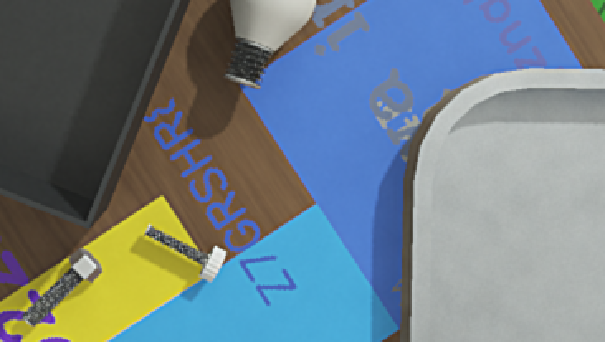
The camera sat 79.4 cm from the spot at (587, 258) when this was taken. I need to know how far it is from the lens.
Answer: 79.4 cm
